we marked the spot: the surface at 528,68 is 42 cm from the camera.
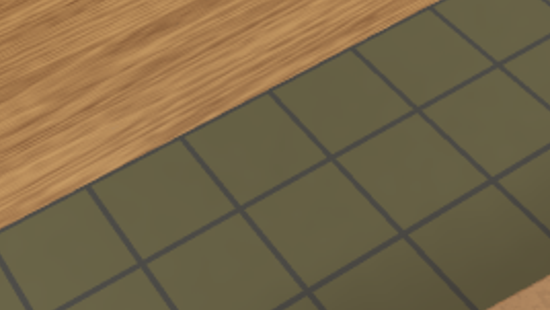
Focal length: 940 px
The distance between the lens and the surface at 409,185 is 38 cm.
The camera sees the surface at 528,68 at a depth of 42 cm.
